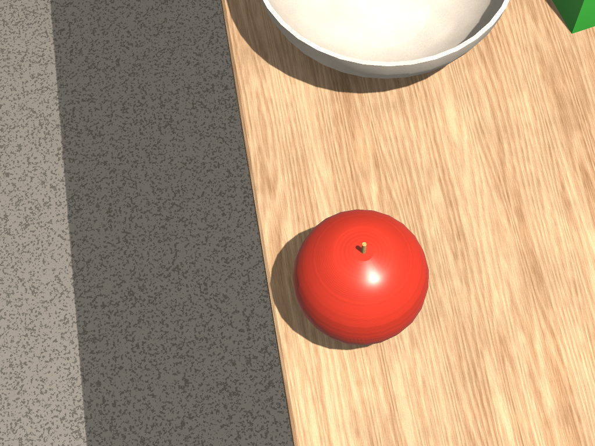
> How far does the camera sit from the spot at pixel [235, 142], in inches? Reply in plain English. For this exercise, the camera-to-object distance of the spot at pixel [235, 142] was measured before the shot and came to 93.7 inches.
The spot at pixel [235, 142] is at a depth of 93.7 inches.
